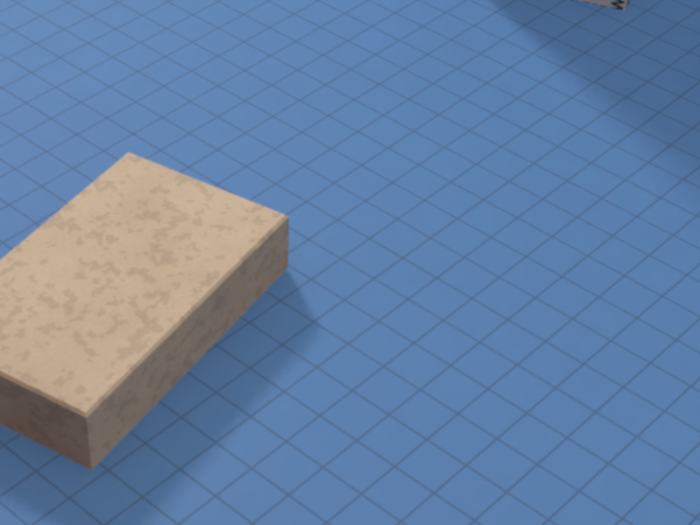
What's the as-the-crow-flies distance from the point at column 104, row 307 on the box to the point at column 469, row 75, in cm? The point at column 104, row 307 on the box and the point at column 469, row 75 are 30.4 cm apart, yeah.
30.4 cm
